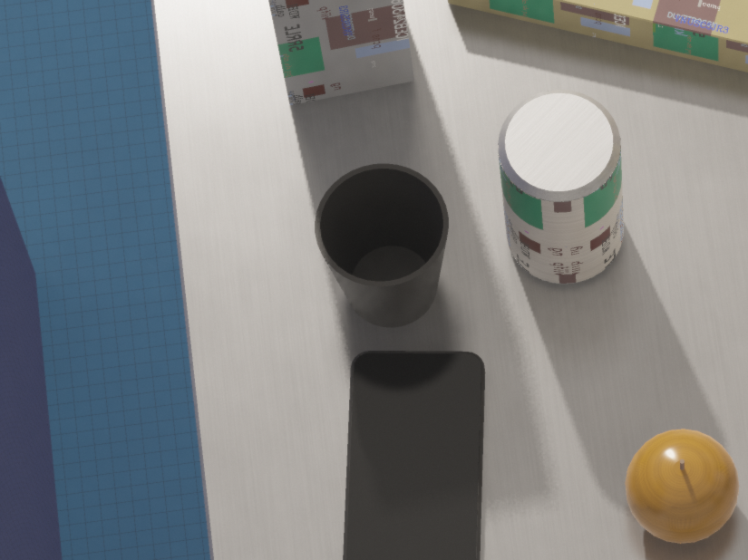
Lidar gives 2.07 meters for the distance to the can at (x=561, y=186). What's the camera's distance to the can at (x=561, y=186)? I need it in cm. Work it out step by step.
Depth ≈ 207.0 cm, as given
No estimate is needed, so the answer is 207.0 cm.
